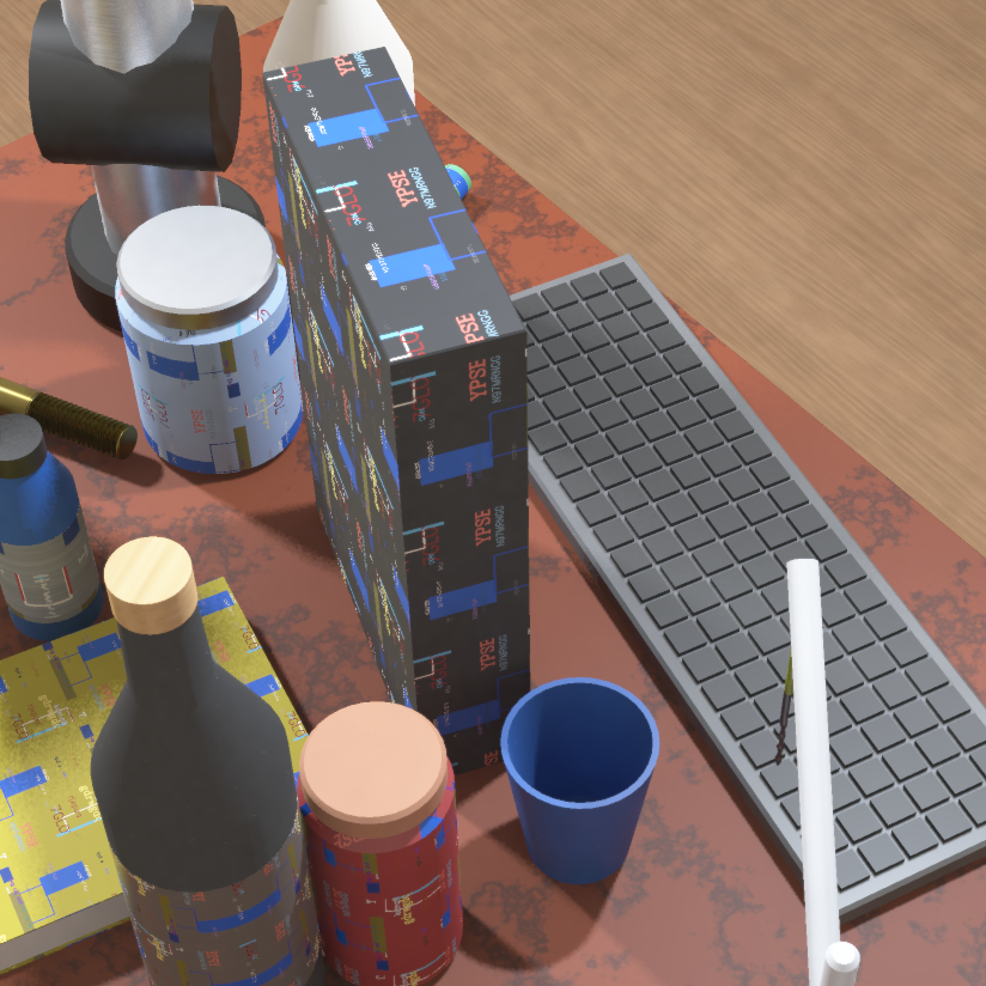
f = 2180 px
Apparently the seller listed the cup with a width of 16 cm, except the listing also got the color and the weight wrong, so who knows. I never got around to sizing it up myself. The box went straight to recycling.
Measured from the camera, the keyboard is 112 cm away.
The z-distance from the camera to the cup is 103 cm.
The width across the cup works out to 7 cm.
